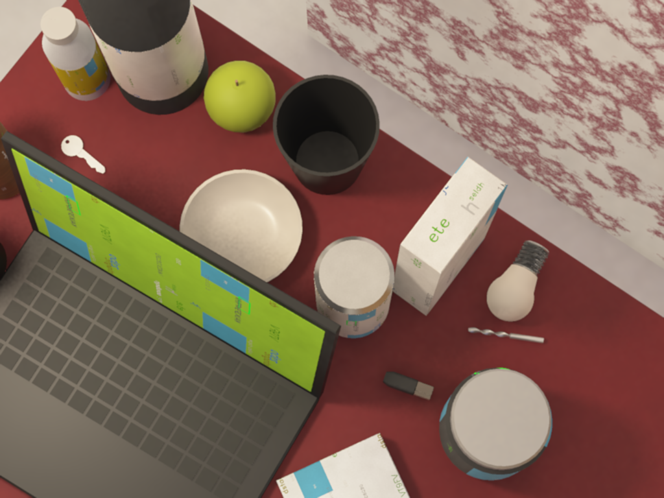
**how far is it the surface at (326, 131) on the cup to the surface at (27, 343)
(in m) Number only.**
0.335

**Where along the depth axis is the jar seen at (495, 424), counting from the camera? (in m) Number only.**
1.065

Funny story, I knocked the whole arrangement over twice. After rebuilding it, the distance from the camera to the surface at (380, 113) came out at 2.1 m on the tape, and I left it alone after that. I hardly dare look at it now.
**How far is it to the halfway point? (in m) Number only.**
1.05

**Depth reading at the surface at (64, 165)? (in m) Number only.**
1.009

